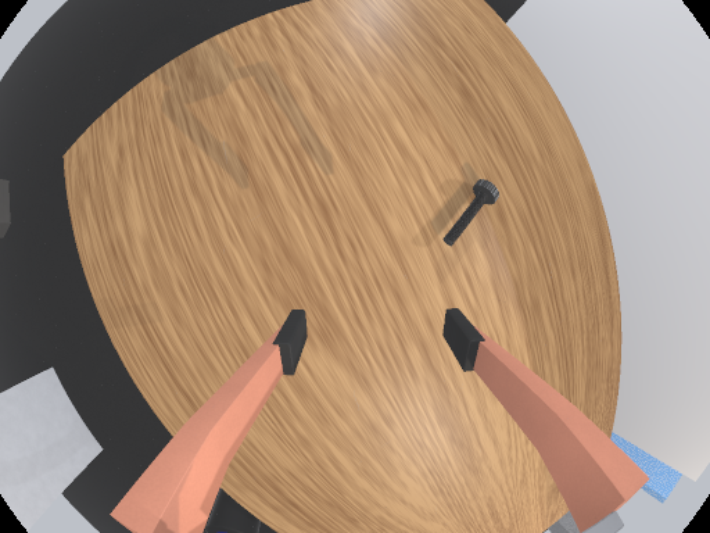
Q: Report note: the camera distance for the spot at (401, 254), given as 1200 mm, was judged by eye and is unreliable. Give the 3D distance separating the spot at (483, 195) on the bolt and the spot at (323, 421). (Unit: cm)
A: 29.5 centimeters
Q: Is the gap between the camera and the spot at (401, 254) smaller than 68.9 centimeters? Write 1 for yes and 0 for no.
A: 1
